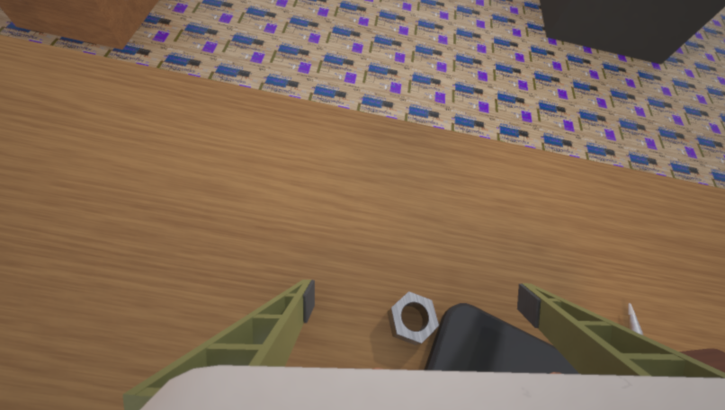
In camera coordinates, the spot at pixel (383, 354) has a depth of 14.8 cm.
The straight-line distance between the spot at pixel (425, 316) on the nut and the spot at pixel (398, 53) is 143.7 cm.
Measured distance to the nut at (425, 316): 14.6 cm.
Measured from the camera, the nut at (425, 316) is 14.6 cm away.
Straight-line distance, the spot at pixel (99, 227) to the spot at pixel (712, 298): 30.8 cm.
